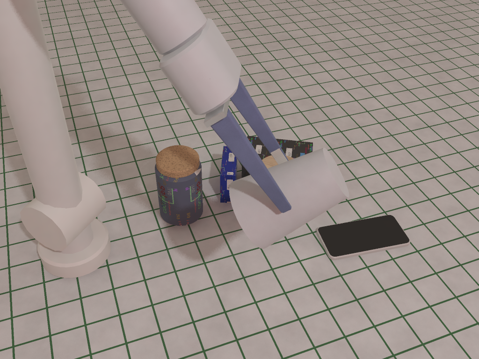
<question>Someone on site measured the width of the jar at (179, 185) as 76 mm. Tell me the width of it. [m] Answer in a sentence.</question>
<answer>The jar at (179, 185) measures 0.076 m across.</answer>
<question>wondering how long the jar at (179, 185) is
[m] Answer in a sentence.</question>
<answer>The span of the jar at (179, 185) along its longest direction is 0.142 m.</answer>
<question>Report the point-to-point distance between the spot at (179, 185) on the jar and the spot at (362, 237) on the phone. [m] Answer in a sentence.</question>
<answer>The 3D distance between the spot at (179, 185) on the jar and the spot at (362, 237) on the phone comes to 0.329 m.</answer>
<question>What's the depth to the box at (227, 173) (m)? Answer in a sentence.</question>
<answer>The scene depth at the box at (227, 173) is 0.893 m.</answer>
